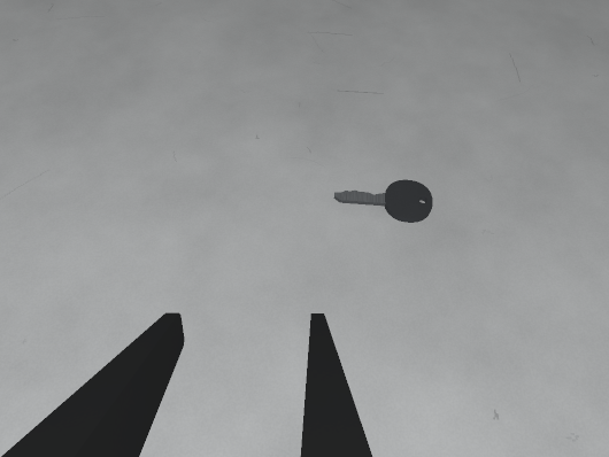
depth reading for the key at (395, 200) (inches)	8
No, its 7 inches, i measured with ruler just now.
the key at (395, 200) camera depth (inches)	7
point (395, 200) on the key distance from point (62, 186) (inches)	6
